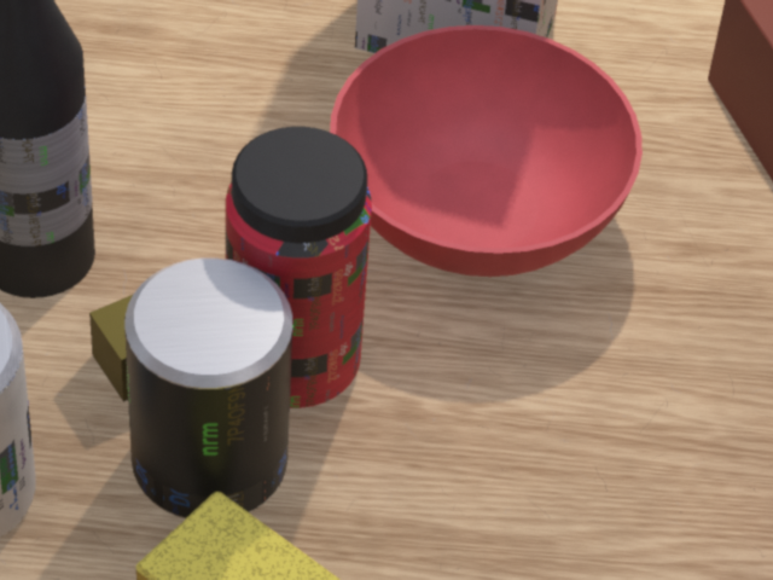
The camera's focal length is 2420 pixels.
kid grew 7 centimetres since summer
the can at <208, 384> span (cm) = 11
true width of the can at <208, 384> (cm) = 7
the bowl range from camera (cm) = 128
